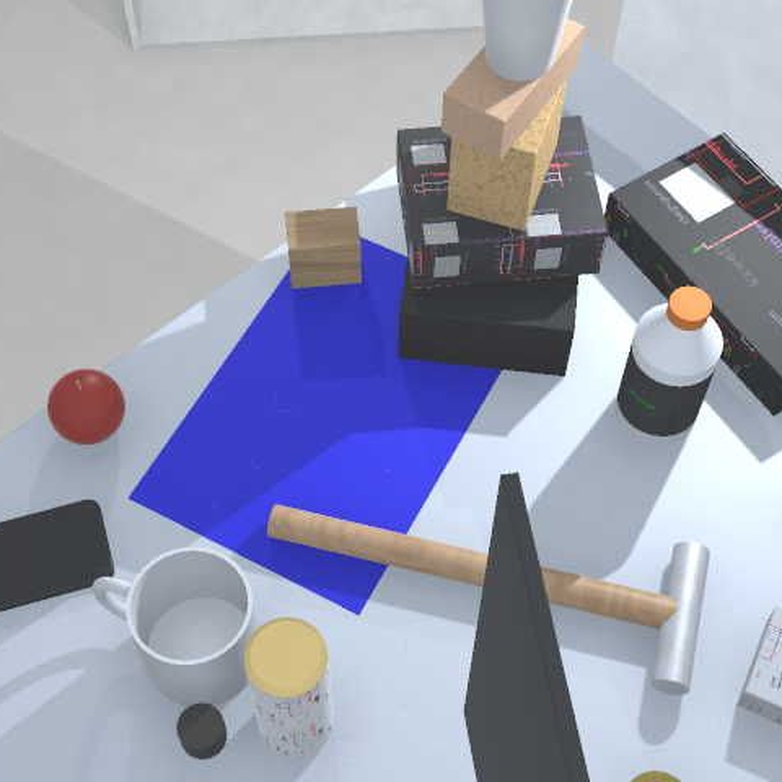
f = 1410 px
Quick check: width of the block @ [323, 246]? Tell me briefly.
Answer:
Maybe 5.9 centimeters.
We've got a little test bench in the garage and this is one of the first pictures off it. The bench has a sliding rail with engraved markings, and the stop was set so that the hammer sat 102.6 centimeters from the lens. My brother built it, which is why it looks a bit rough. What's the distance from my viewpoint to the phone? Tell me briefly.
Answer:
Depth: 105.7 centimeters.
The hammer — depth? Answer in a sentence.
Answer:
That's 102.6 centimeters.
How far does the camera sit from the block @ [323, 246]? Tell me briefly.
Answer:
Depth: 115.1 centimeters.
